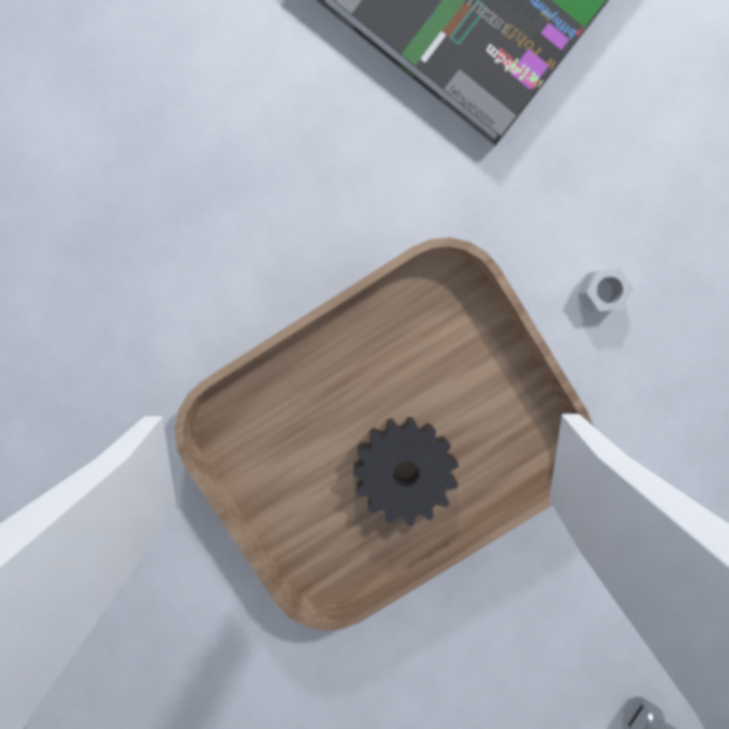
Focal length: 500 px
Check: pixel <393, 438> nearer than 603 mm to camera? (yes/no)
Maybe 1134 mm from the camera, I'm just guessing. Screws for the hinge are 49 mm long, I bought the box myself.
yes
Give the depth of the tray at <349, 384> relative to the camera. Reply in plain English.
The camera sees the tray at <349, 384> at a depth of 247 mm.
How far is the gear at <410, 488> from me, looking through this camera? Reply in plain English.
The gear at <410, 488> sits 236 mm from the camera.
